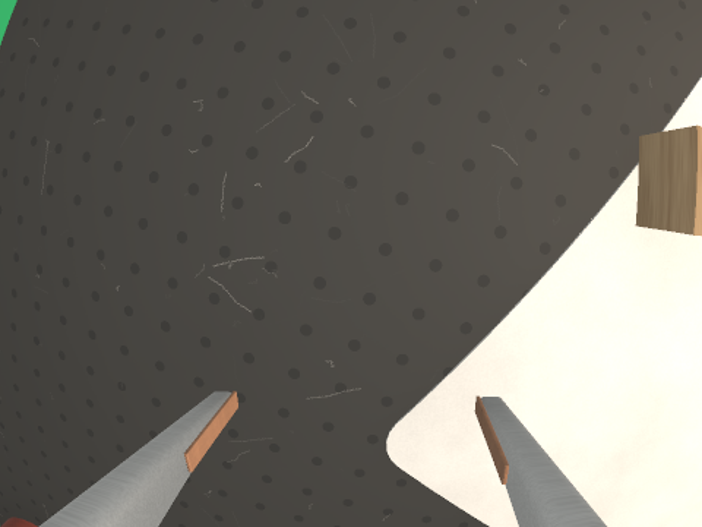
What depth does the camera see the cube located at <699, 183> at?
83 millimetres
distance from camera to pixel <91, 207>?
130 millimetres
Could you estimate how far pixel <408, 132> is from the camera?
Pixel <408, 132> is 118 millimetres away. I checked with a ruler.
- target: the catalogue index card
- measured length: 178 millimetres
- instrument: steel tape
118 millimetres
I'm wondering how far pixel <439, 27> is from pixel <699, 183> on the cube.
89 millimetres
